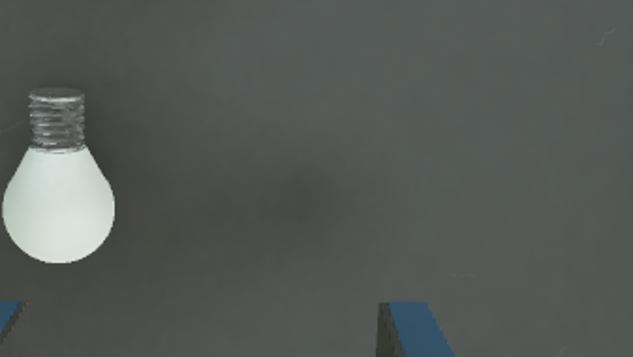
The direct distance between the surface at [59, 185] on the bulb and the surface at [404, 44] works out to 0.117 m.
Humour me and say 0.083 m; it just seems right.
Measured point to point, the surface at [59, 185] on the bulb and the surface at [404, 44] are 0.117 m apart.
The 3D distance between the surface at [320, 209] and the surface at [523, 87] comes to 0.077 m.
